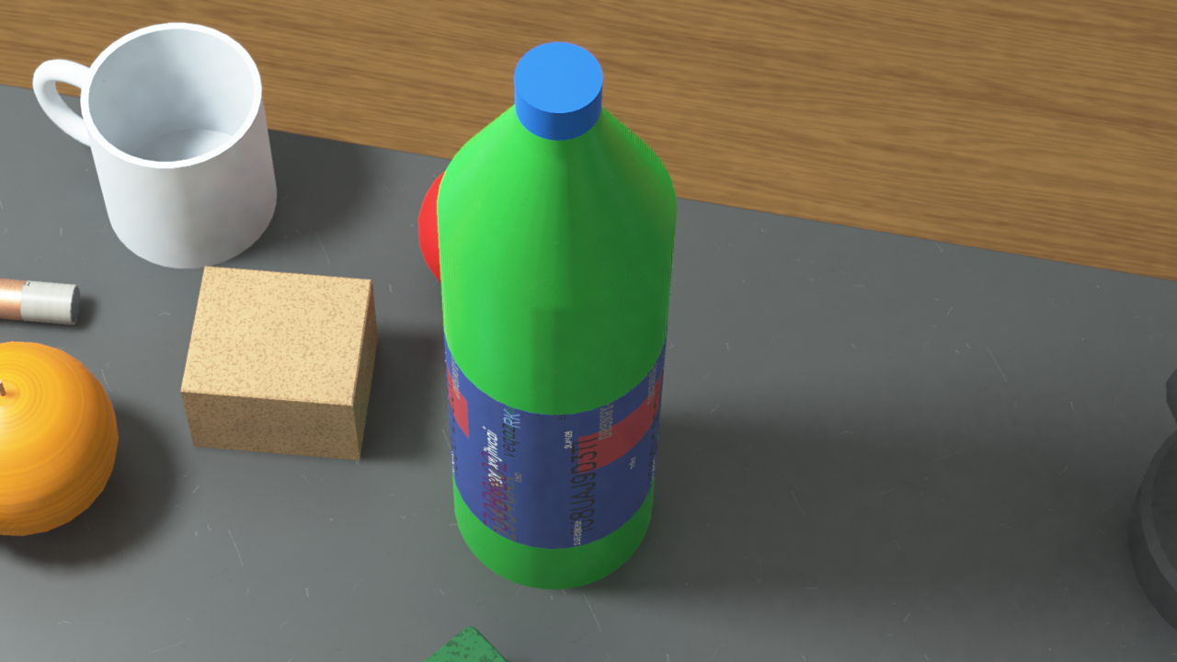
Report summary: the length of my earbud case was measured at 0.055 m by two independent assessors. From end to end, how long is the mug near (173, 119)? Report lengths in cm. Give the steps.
Depth ≈ 117.9 cm
Edges: (129, 34), (209, 265)
Apparent span = √((209 − 129)² + (265 − 34)²) = 244 px
Focal length ≈ 2570 px
Actual span = depth × apparent span ÷ focal length = 117.9 × 244 ÷ 2570 = 11.2 cm
